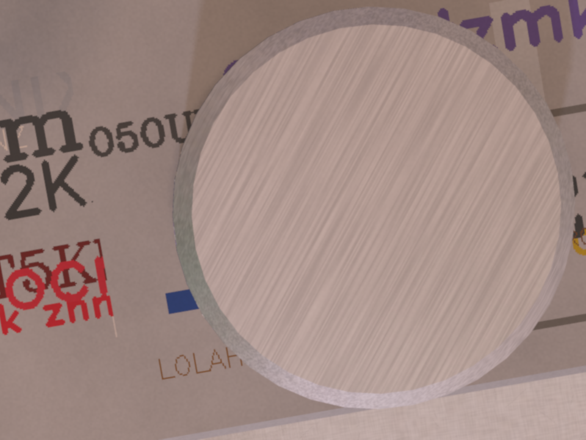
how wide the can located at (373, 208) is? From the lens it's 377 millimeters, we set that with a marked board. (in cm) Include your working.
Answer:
Depth = 37.7 cm (from the question)
Endpoints: (193, 297), (553, 117)
Apparent span = √((553 - 193)² + (297 - 117)²) = 402 px
Focal length ≈ 1420 px
Actual span = depth × apparent span / focal length = 37.7 × 402 / 1420 = 10.7 cm
